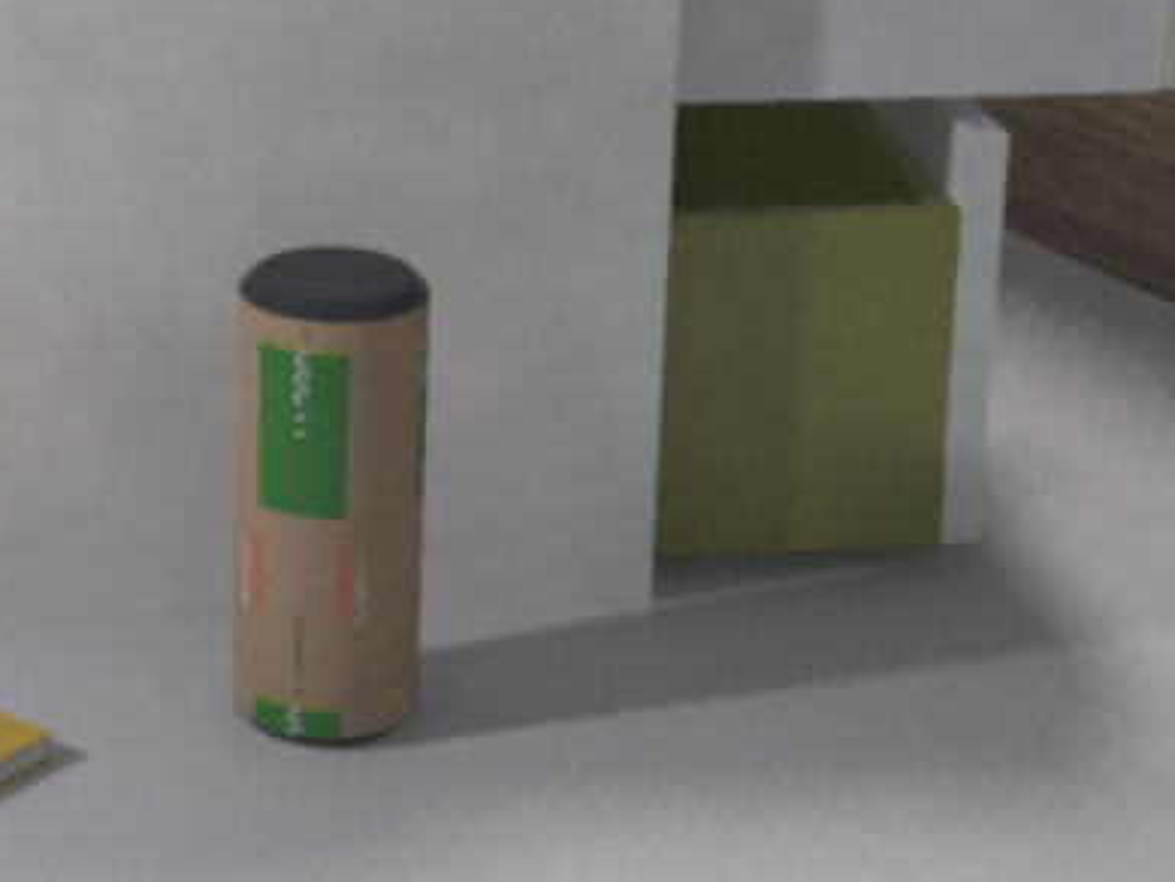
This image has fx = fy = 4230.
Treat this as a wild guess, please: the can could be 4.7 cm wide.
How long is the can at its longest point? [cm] around 14 centimeters
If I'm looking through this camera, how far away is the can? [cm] around 116.3 centimeters
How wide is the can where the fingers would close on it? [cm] around 5.1 centimeters
